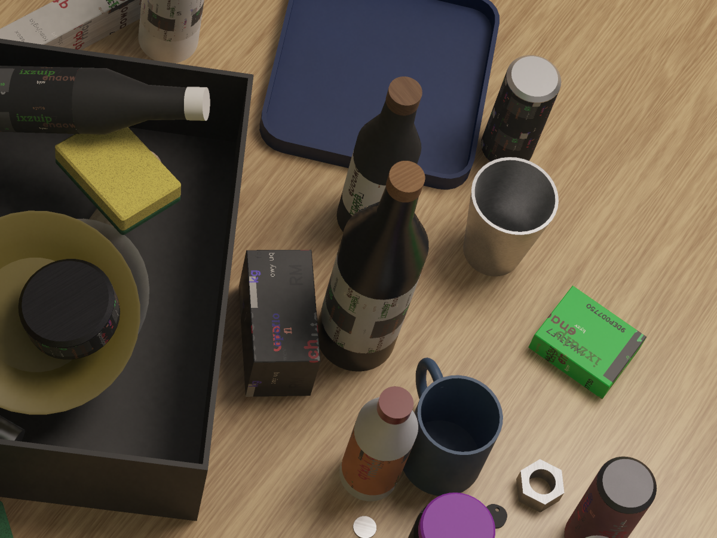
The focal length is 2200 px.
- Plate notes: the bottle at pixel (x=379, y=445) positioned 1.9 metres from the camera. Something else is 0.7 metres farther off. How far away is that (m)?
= 2.6
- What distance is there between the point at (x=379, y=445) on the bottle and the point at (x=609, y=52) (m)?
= 0.58
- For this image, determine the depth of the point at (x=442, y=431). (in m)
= 2.04
